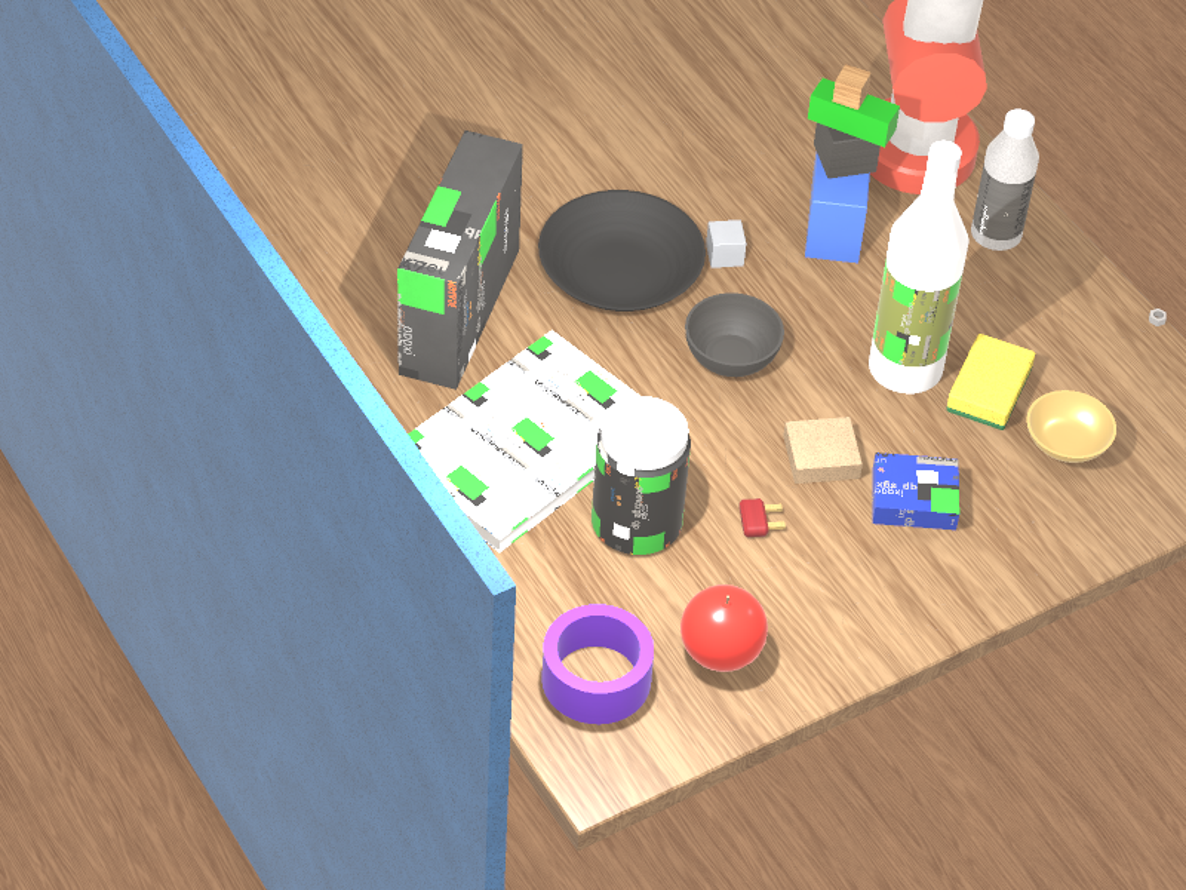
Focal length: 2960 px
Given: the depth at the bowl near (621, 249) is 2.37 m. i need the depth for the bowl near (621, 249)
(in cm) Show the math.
Distance from the camera ≈ 237.0 cm (as stated)
There's nothing to calculate: the depth is 237.0 cm.
